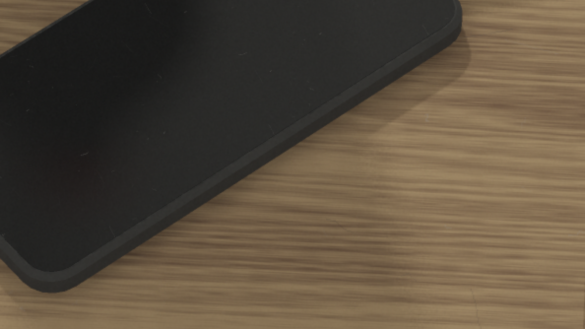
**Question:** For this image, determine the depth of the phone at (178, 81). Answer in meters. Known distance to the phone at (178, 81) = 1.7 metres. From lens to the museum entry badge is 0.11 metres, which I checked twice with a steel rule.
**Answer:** 1.7 metres

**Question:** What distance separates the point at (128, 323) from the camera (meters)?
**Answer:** roughly 1.65 metres

